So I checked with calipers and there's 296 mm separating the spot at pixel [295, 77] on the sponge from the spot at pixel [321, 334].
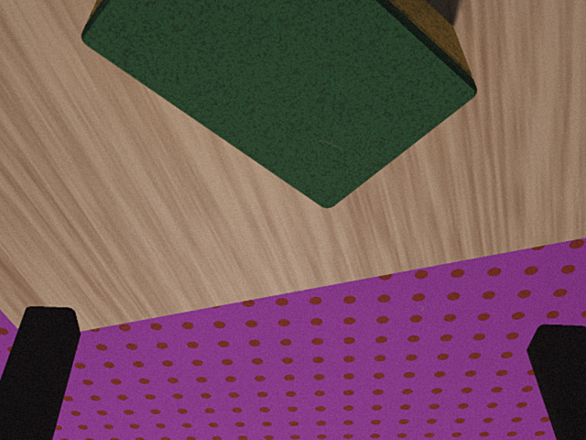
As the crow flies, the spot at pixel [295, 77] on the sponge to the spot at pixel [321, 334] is 296 mm.
